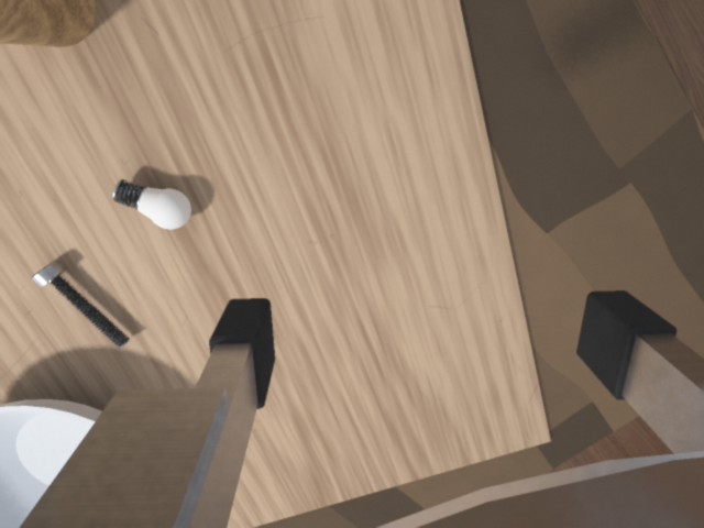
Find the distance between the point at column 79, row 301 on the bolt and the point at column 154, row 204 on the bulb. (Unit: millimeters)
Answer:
73 millimeters
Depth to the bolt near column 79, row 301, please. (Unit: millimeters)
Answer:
240 millimeters
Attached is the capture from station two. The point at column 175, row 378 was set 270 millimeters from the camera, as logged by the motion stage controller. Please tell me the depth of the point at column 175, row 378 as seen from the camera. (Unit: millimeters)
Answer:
270 millimeters
